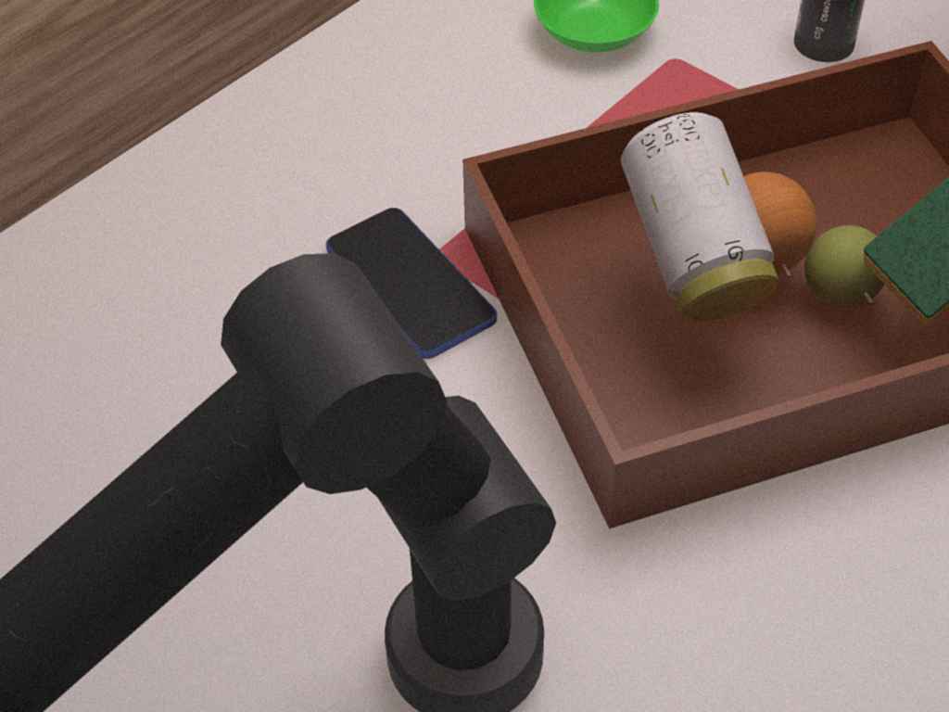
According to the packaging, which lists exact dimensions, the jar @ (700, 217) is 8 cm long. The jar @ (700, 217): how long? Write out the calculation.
True span ~ 8.0 cm, as given
So the length is 8.0 cm.
